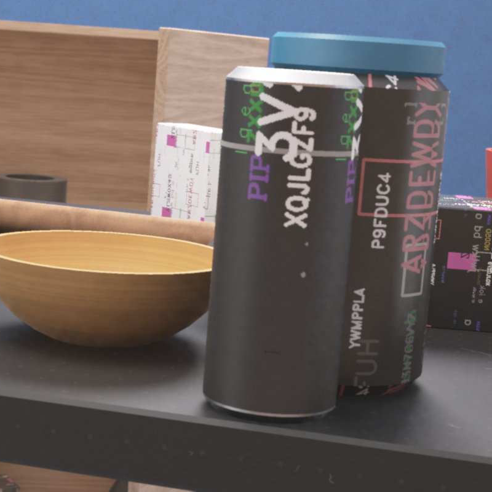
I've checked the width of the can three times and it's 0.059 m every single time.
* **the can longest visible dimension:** 0.152 m
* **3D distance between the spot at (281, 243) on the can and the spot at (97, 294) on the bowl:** 0.128 m
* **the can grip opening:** 0.059 m
